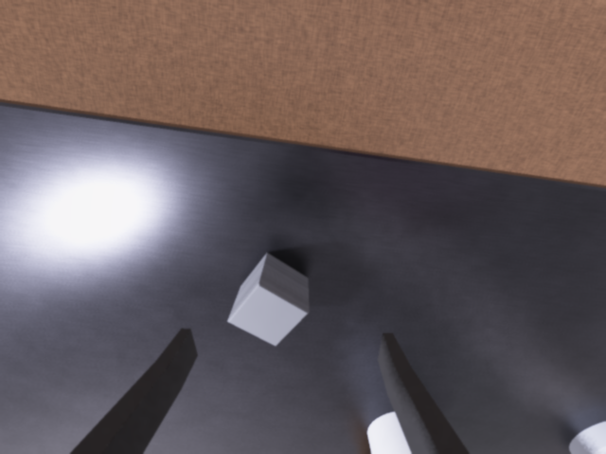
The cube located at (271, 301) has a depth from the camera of 5.9 inches.
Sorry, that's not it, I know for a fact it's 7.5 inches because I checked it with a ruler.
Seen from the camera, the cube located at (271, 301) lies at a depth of 7.5 inches.
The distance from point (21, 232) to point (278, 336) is 10.2 inches.
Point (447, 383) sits 12.2 inches from the camera.
